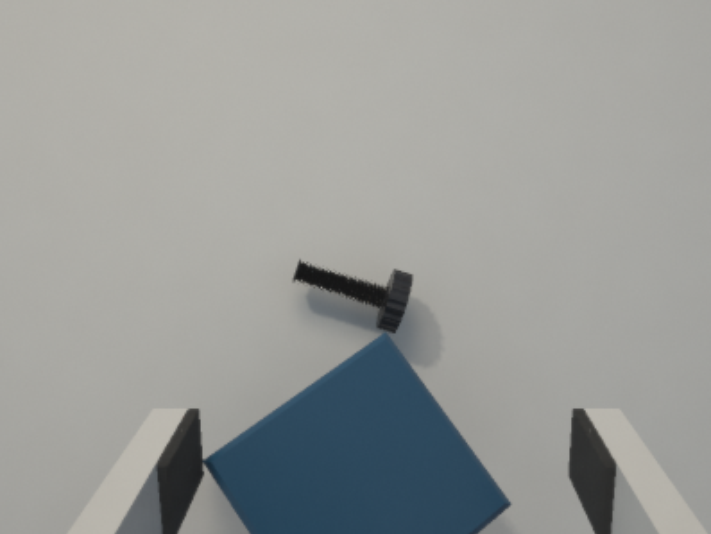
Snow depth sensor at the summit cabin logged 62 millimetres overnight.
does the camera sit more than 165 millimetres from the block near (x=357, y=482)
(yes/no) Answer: no
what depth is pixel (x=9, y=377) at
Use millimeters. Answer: 163 millimetres
